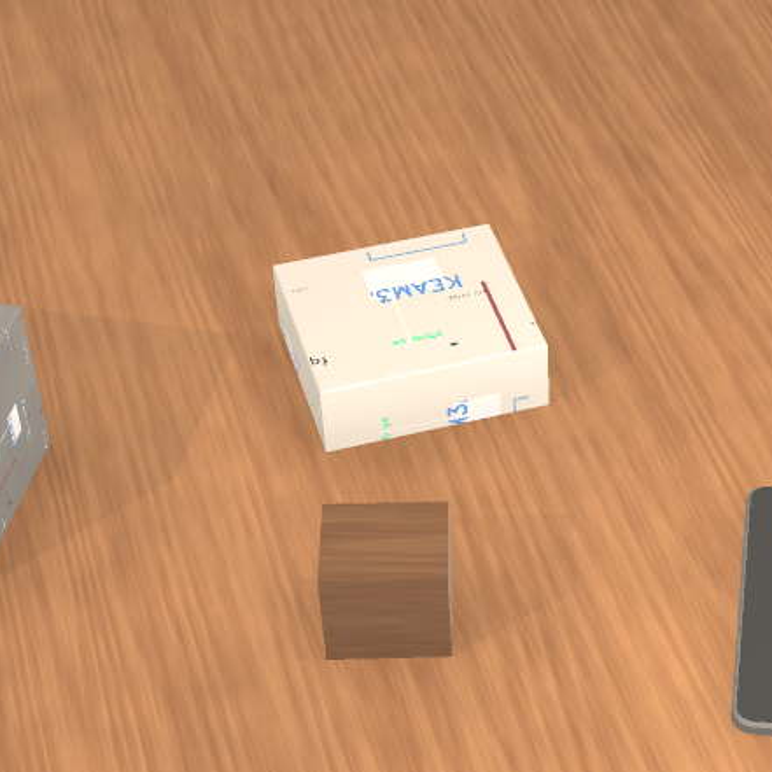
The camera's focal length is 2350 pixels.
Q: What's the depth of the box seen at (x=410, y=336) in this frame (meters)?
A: 1.161 metres
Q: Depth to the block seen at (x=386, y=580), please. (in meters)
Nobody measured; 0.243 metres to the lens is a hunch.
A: 1.029 metres
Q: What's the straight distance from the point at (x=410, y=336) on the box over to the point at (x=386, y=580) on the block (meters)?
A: 0.177 metres
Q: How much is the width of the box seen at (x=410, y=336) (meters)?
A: 0.12 metres
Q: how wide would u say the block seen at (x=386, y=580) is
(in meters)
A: 0.059 metres
